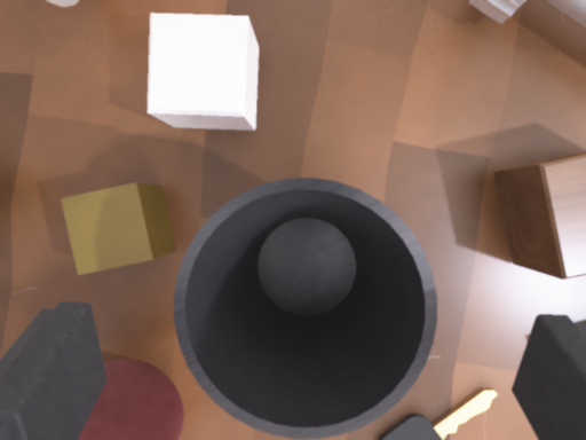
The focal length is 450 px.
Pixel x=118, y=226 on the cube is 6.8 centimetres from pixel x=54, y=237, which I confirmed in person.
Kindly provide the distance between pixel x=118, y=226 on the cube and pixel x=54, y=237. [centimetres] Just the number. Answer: 6.8
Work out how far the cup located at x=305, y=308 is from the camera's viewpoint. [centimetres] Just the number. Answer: 25.2
